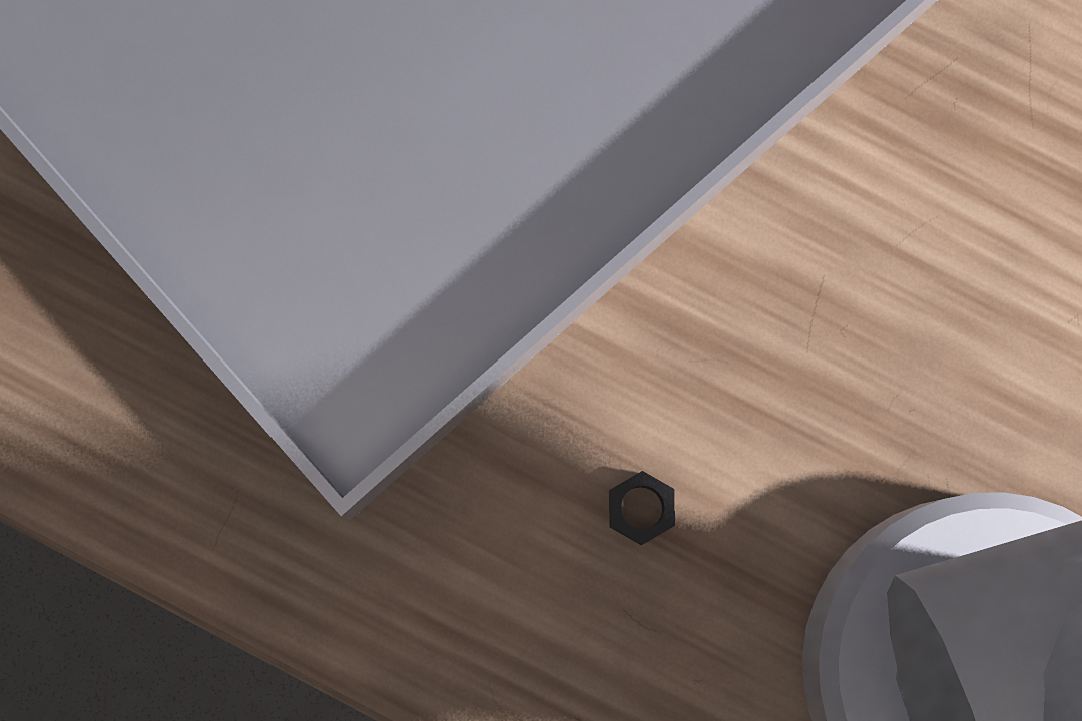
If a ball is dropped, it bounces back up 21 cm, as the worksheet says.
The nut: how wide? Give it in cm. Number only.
1.6
